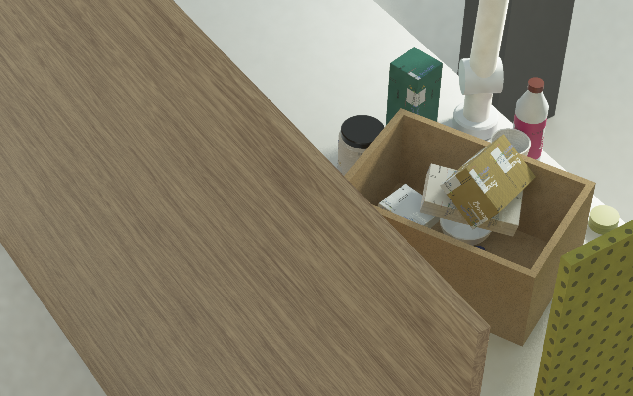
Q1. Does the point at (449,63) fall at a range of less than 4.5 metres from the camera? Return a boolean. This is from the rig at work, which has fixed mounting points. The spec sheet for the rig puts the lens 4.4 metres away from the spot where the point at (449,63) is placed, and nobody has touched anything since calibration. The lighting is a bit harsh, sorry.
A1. true

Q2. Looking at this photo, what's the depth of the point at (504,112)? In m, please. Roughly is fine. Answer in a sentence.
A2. The point at (504,112) has a depth from the camera of 4.1 metres.

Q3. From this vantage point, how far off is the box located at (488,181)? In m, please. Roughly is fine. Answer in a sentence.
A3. Along the camera's viewing axis, the box located at (488,181) is 2.4 metres out.

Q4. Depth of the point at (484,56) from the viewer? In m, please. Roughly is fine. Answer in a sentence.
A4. The z-distance from the camera to the point at (484,56) is 2.6 metres.

